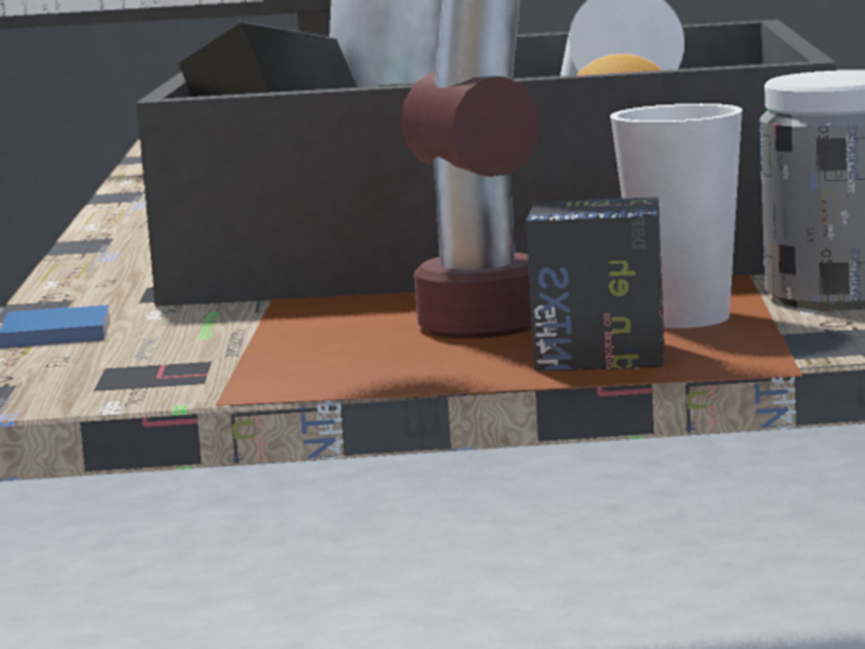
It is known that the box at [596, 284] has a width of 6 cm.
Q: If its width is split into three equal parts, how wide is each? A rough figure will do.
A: That comes to 2 cm.
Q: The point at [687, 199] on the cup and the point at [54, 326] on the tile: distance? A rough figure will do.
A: I get 34 cm.
